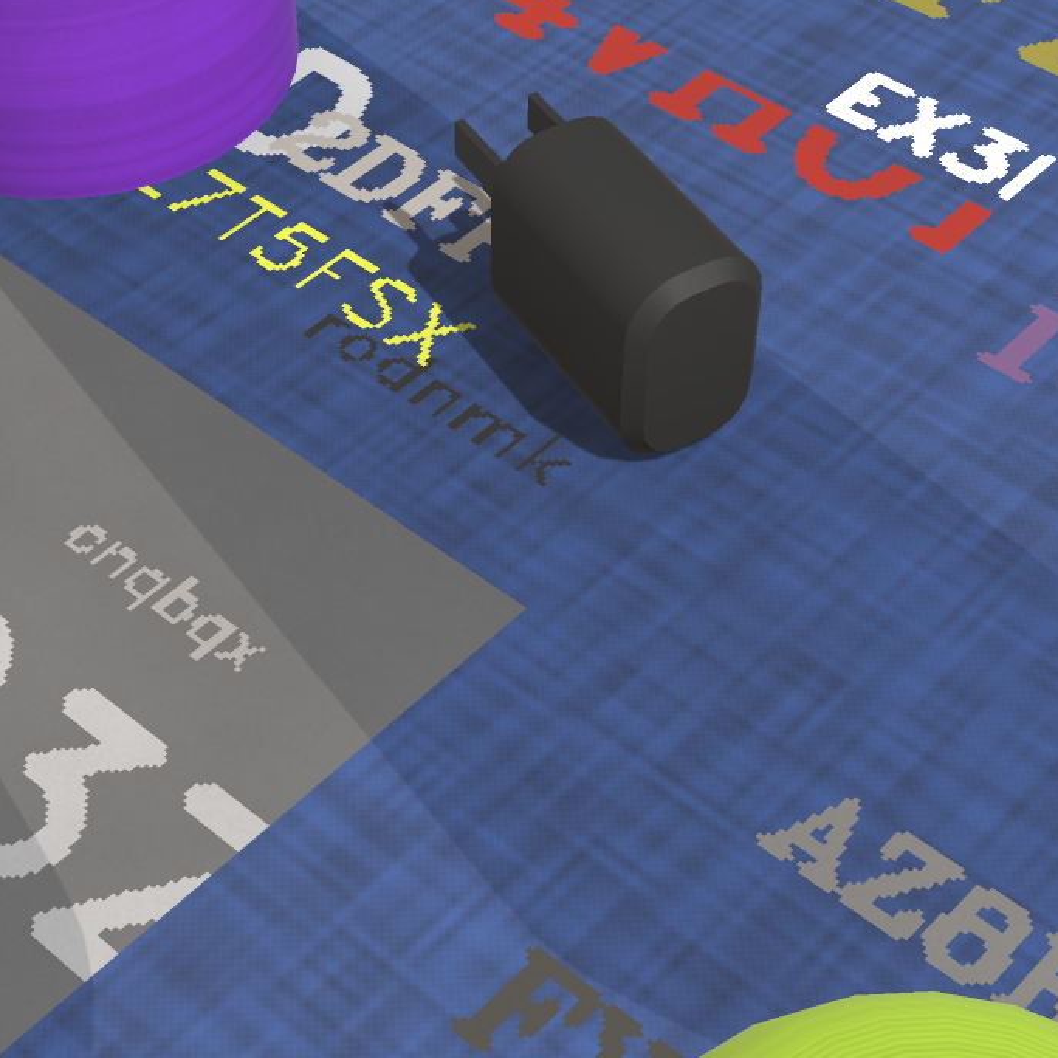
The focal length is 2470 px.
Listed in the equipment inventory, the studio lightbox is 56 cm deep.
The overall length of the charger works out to 4.9 cm.
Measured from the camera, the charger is 33.5 cm away.
